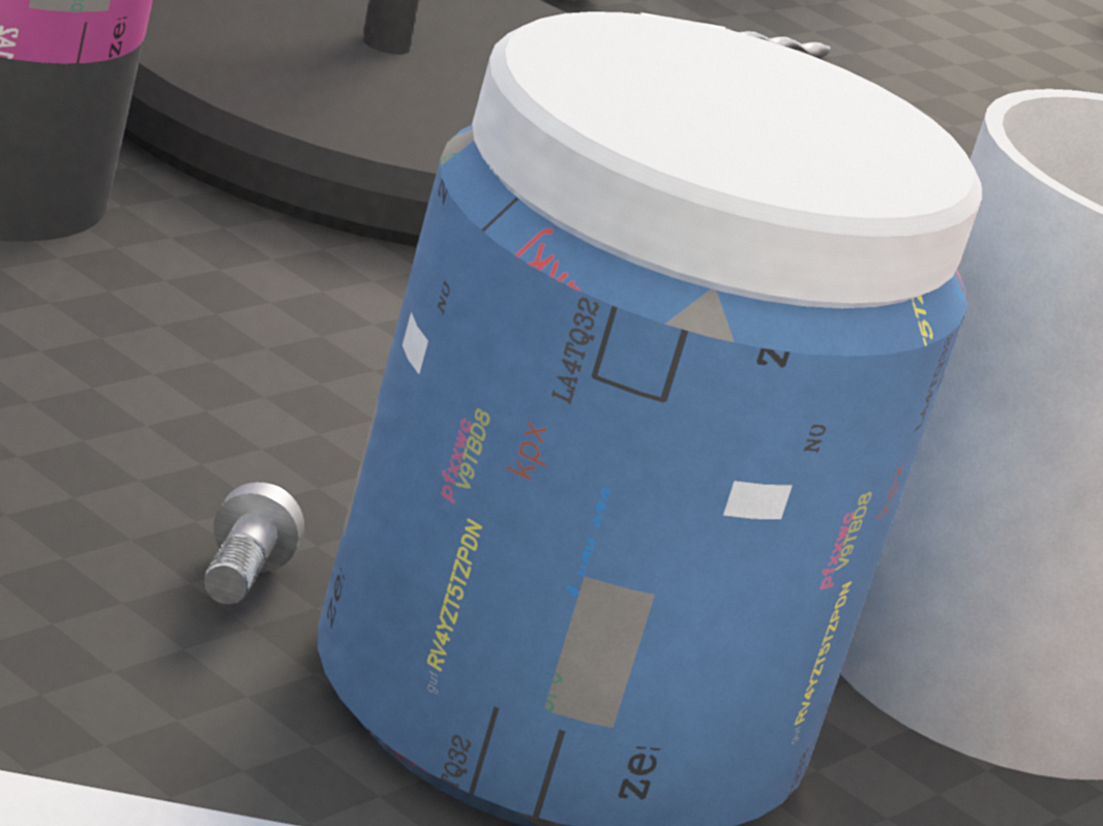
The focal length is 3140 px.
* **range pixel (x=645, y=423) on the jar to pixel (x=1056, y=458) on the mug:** 4 inches
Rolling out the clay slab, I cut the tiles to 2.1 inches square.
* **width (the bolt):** 0.5 inches
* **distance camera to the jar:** 18.2 inches
